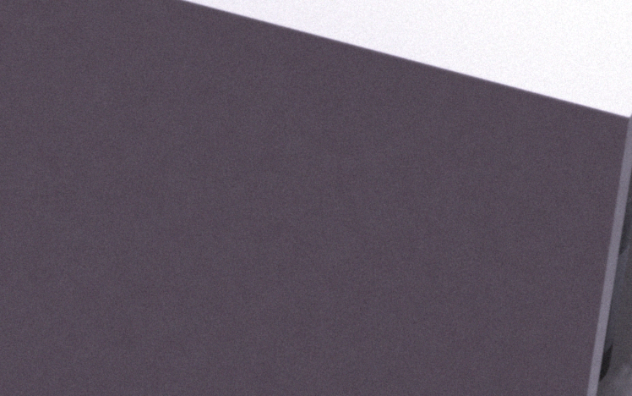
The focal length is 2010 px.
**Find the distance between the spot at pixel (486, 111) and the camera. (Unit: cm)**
Approximately 54 cm

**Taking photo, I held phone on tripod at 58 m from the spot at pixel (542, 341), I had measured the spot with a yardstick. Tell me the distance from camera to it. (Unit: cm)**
That 58 m doesn't fit this picture. I'd estimate 58 cm.

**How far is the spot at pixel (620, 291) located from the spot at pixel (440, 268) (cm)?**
Approximately 17.8 cm

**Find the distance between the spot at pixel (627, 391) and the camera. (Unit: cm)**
Approximately 75.7 cm

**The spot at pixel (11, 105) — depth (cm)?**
Approximately 61.4 cm

